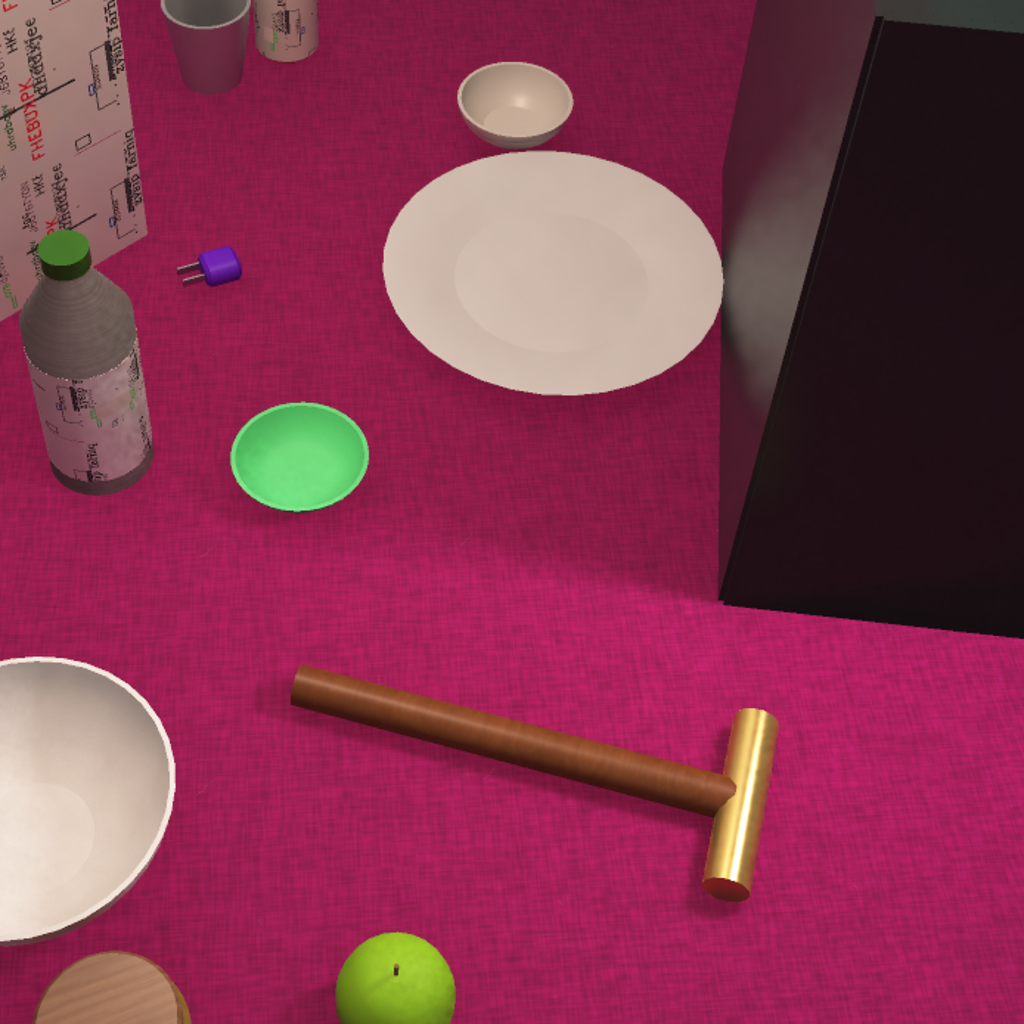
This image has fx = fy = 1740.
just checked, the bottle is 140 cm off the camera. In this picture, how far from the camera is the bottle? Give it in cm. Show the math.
Distance from the camera = 140.0 cm, as given
So the depth is 140.0 cm.
